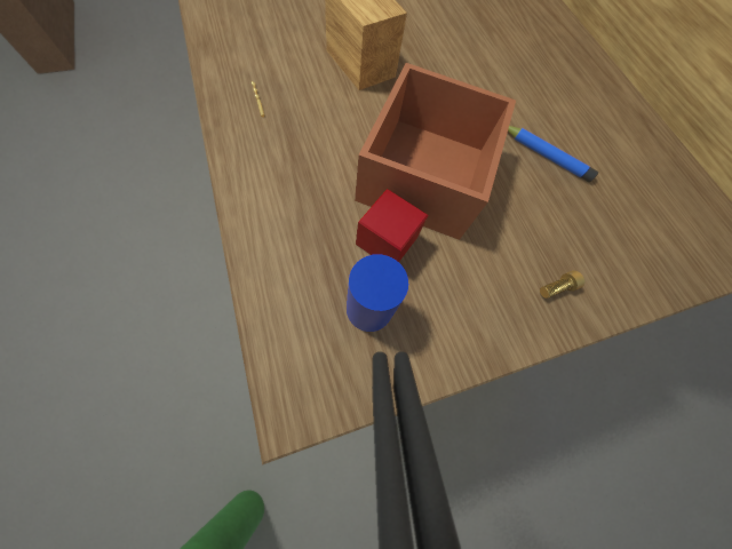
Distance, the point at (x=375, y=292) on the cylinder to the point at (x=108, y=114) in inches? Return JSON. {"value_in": 61.1}
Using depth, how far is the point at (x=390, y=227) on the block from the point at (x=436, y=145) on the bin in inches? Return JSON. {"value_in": 6.2}
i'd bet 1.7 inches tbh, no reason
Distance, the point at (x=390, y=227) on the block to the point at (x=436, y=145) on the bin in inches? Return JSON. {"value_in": 6.2}
